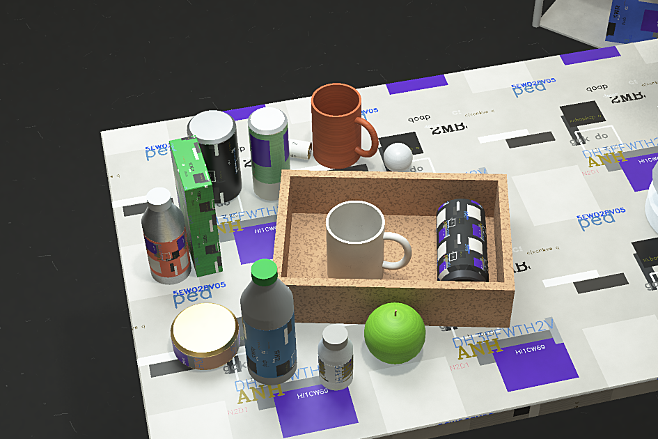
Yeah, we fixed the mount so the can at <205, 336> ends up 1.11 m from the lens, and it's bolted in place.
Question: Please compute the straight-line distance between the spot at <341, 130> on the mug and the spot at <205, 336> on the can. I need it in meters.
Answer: 0.27 m

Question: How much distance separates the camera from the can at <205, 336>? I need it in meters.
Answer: The camera is 1.11 m from the can at <205, 336>.

